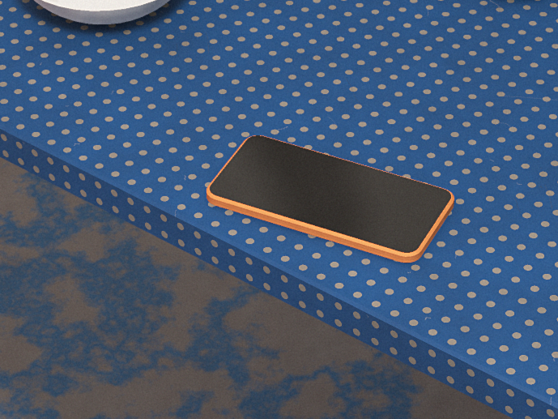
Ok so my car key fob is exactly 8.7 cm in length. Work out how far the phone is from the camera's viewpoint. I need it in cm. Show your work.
Real span ≈ 15.2 cm
Endpoints: (223, 167), (438, 230)
Span in the image = √((438 − 223)² + (230 − 167)²) = 224 px
Focal length ≈ 2260 px
Distance = focal length × real span / span in the image = 2260 × 15.2 / 224 = 153.4 cm
